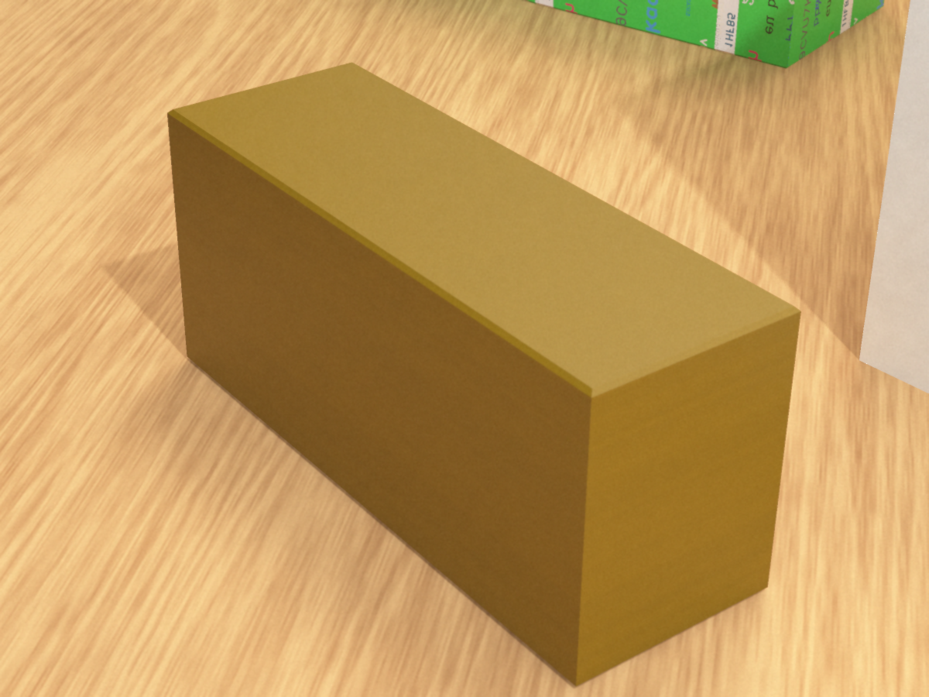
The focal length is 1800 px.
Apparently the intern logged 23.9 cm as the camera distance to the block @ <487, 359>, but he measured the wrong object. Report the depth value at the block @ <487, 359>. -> About 30.3 cm.
